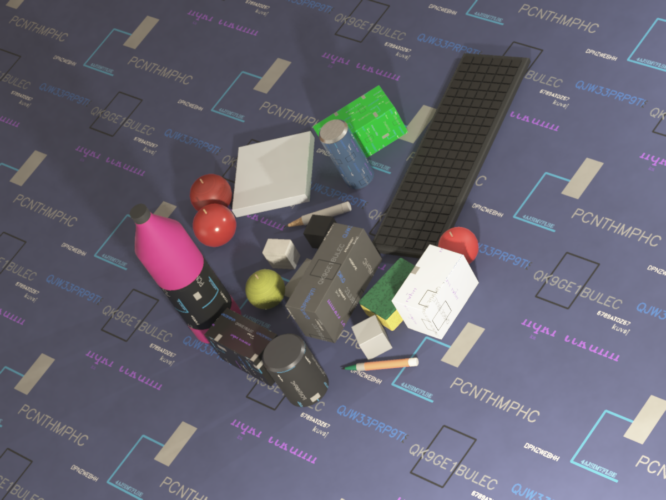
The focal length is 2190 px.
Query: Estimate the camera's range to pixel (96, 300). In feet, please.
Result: 12.7
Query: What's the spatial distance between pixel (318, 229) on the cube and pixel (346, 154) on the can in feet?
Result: 0.4
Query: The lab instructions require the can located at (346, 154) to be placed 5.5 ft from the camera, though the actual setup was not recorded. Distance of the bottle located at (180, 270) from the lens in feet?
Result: 11.7
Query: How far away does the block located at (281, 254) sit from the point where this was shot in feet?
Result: 12.2
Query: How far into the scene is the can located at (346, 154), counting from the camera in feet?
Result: 12.2
